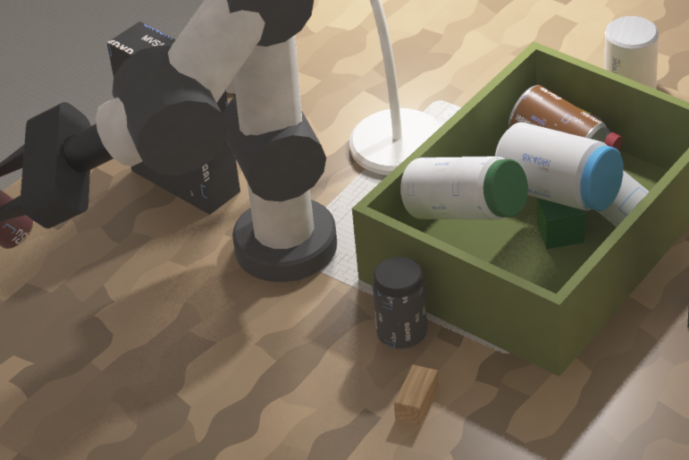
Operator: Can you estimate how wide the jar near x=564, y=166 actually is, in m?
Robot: 0.08
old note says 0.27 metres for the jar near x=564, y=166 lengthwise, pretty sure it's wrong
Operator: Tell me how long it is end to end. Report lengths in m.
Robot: 0.16
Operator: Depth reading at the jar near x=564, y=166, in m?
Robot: 2.19
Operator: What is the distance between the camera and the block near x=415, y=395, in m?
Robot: 2.08
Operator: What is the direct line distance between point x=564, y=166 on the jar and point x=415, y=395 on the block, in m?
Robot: 0.33
